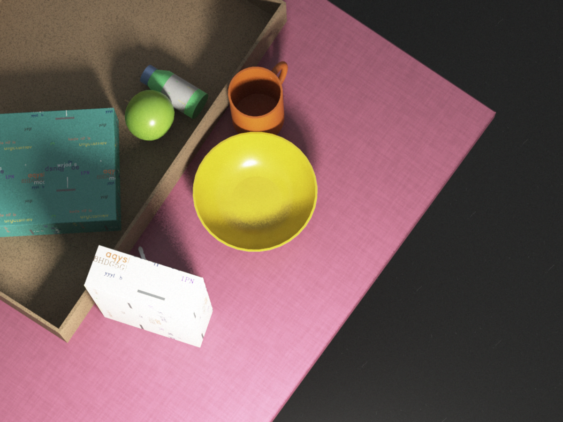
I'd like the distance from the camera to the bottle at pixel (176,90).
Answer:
241 centimeters
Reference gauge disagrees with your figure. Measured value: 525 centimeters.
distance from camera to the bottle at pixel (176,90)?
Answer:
525 centimeters
